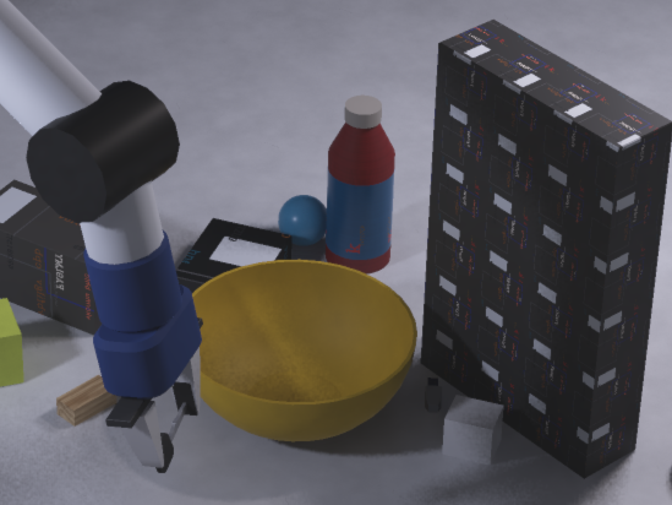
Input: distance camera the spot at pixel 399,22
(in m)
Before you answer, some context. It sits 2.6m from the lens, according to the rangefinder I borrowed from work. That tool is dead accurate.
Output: 2.6m from the camera.
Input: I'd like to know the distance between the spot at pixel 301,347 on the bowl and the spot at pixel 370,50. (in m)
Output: Straight line: 0.5m.
